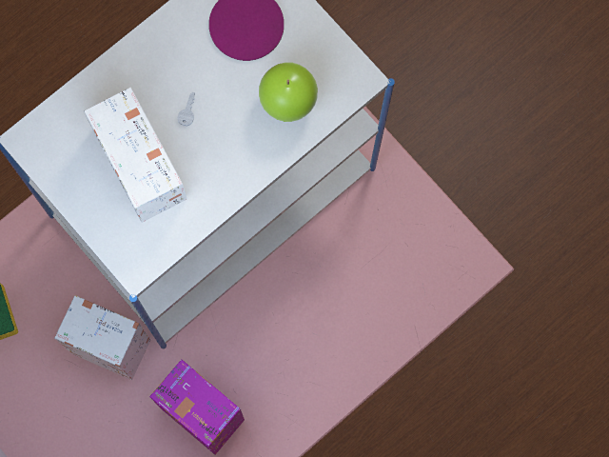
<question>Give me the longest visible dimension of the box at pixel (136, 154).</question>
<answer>0.14 m</answer>
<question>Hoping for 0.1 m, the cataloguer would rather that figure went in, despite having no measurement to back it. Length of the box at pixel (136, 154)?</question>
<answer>0.14 m</answer>
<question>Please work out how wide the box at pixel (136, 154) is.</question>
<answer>0.06 m</answer>
